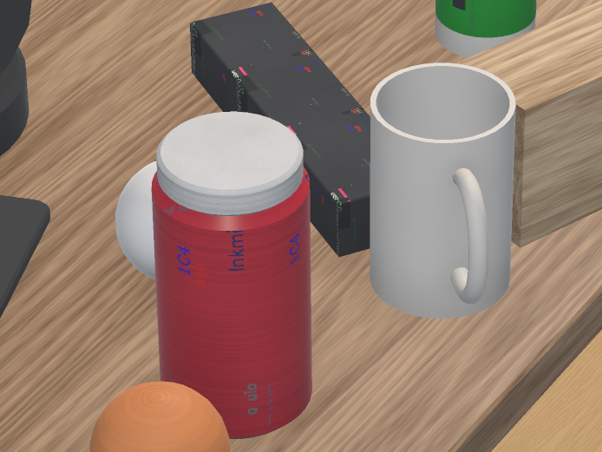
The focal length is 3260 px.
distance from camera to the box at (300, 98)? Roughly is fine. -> ~1.8 metres
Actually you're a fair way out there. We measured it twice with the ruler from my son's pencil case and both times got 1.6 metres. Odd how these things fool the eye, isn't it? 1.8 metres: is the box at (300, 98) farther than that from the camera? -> no
